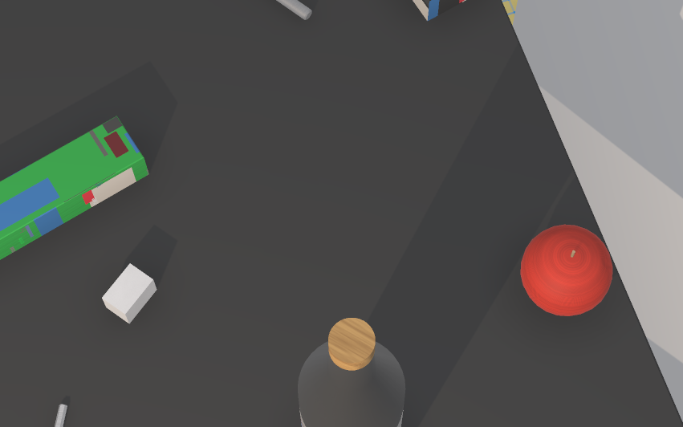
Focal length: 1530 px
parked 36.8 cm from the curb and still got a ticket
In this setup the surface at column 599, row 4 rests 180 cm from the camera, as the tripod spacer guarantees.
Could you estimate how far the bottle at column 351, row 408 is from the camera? about 105.3 cm
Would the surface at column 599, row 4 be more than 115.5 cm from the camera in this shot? yes
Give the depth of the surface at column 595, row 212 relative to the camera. about 209 cm
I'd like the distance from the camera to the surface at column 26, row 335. about 130.5 cm
